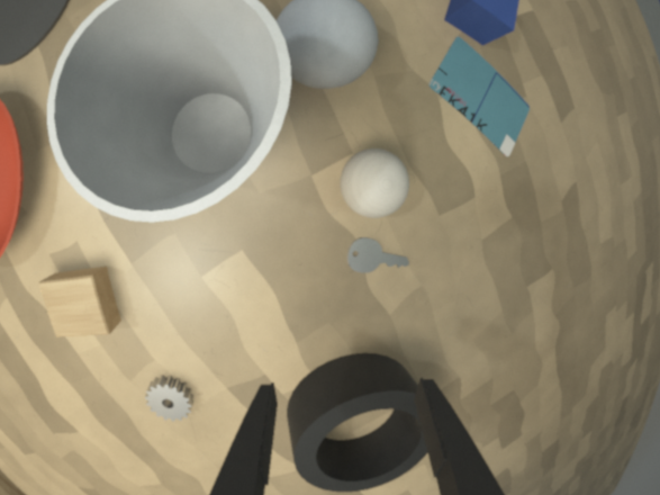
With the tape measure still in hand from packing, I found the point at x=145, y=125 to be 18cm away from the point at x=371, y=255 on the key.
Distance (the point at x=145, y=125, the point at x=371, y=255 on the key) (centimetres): 18
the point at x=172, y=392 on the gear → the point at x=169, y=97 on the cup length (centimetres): 22
